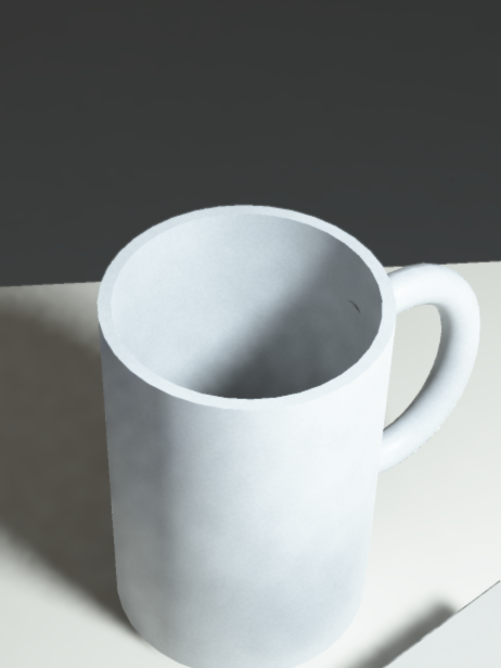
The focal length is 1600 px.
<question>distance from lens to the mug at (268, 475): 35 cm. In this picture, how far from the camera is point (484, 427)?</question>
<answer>~46.7 cm.</answer>
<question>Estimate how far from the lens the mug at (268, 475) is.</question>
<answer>35 cm.</answer>
